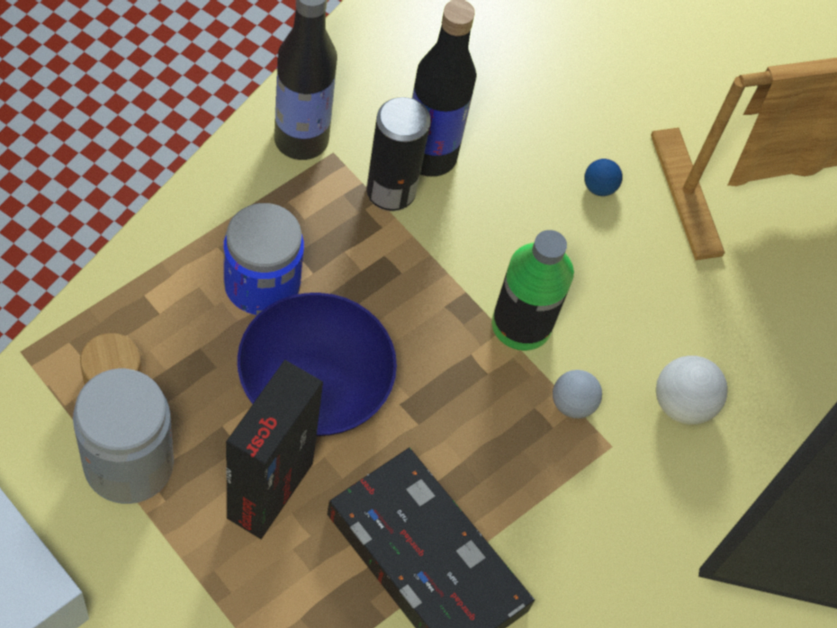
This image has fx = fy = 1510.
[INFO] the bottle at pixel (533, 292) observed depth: 5 ft.
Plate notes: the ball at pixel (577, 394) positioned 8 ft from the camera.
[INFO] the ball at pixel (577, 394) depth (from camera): 8 ft.
